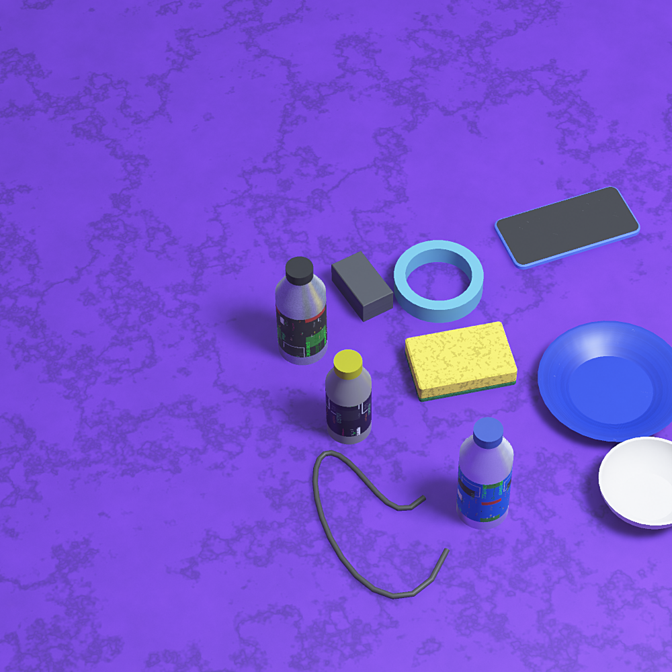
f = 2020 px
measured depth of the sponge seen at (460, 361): 221 centimeters.
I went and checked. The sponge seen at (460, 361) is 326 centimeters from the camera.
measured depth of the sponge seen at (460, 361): 326 centimeters.
